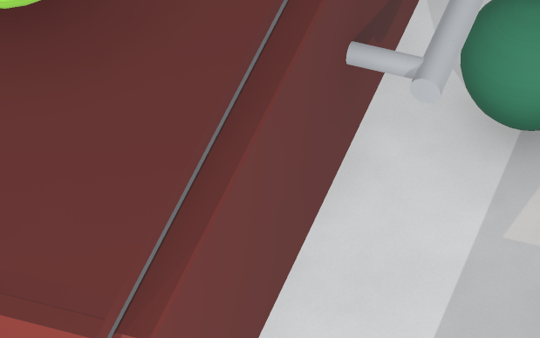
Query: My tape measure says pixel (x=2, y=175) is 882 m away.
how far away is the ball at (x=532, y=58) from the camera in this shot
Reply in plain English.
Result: I'd say 1136 millimetres.
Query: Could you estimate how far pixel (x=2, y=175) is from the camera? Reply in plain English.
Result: About 882 millimetres, going by the photo. Is 882 m a typo?
